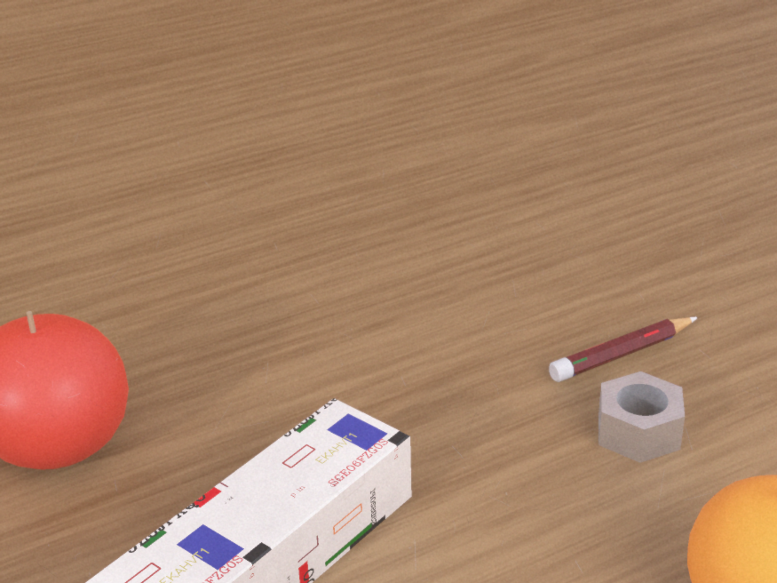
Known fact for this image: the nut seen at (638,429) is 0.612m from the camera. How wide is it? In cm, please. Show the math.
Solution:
Depth = 61.2 cm (your figure)
Opposite edges: (598, 417), (684, 417)
Apparent size = 684 − 598 = 86 px
Focal length ≈ 1320 px
Actual size = depth × apparent size / focal length = 61.2 × 86 / 1320 = 4.0 cm
